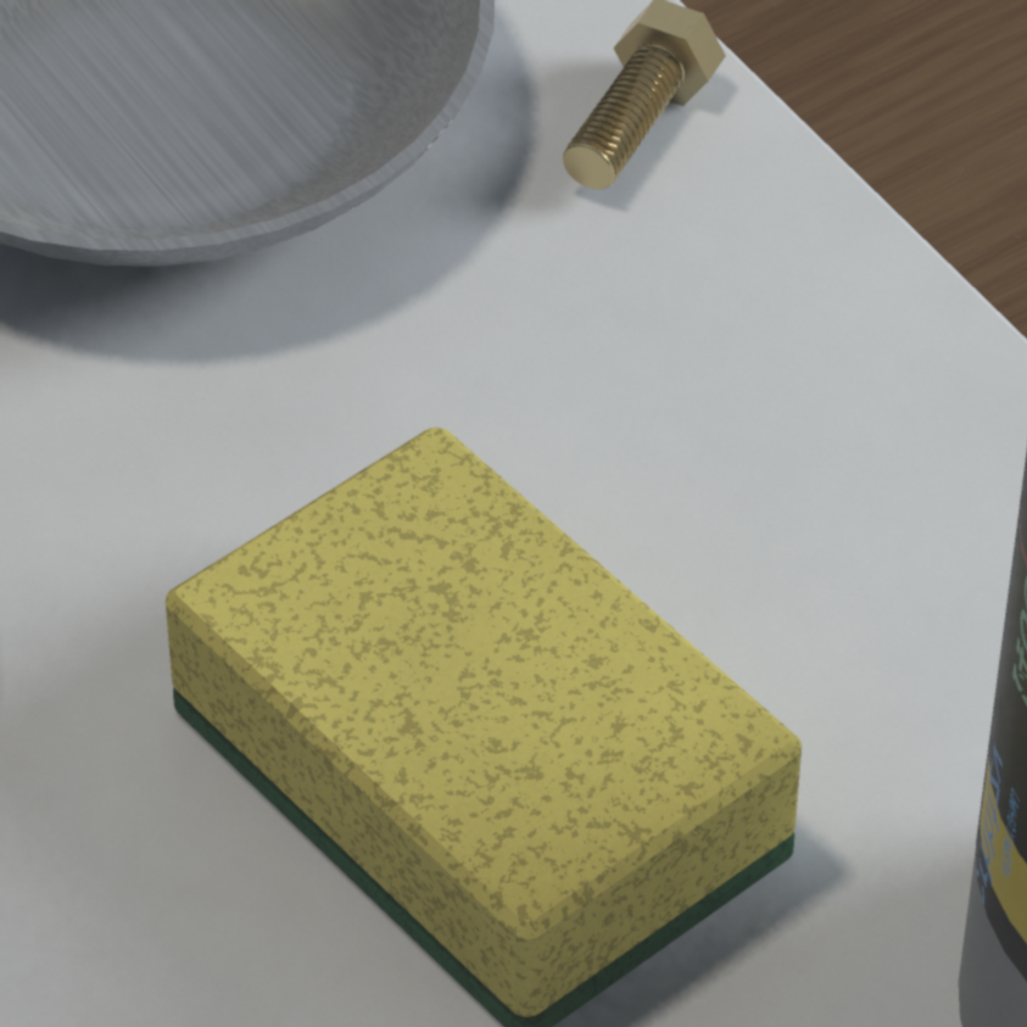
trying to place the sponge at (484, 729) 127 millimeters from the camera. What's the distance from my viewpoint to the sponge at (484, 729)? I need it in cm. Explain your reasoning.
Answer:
Real size ≈ 10.5 cm
Endpoints: (277, 523), (694, 924)
Size in pixels = √((694 - 277)² + (924 - 523)²) = 579 px
Focal length ≈ 4710 px
Depth = focal length · real size / size in pixels = 4710 · 10.5 / 579 = 85.4 cm
